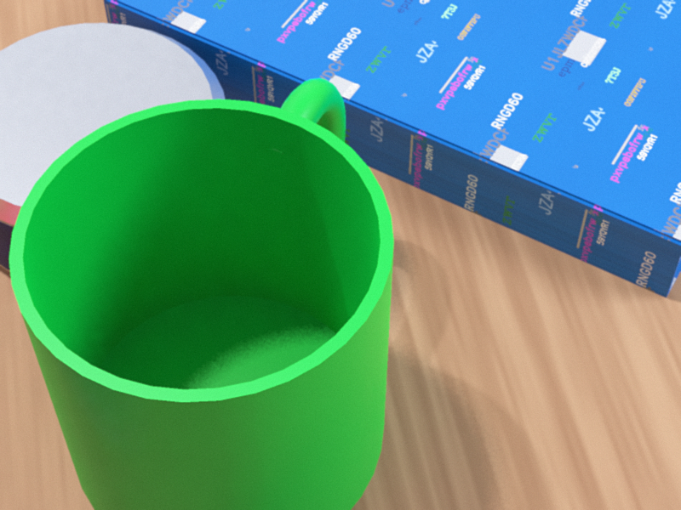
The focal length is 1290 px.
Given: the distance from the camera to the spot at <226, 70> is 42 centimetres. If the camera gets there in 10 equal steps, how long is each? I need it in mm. 42 mm.
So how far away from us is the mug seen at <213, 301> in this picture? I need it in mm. 379 mm.
